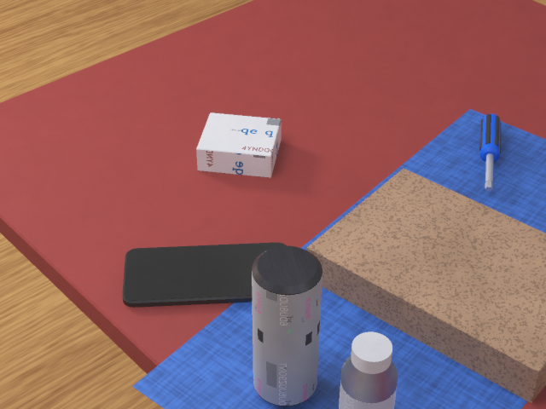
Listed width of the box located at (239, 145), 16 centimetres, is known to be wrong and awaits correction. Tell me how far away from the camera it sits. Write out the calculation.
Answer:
True size ≈ 8.5 cm
Edge pixels: (199, 141), (278, 148)
Size in the image = √((278 - 199)² + (148 - 141)²) = 79 px
Focal length ≈ 980 px
Depth = focal length · true size / size in the image = 980 · 8.5 / 79 = 105.4 cm
